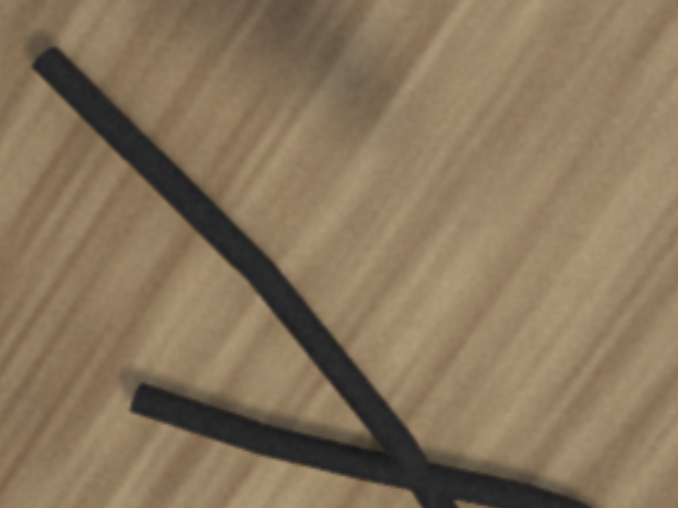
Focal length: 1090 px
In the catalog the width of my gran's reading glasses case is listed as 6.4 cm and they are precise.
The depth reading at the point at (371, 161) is 19 cm.
